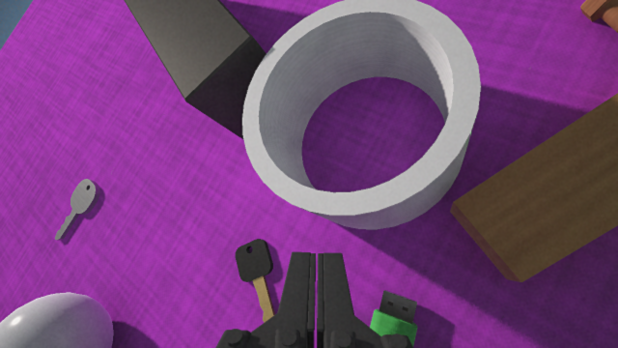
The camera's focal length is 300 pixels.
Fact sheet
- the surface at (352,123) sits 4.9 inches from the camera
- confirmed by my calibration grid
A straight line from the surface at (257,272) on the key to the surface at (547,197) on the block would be 3.8 inches long.
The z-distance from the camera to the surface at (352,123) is 4.9 inches.
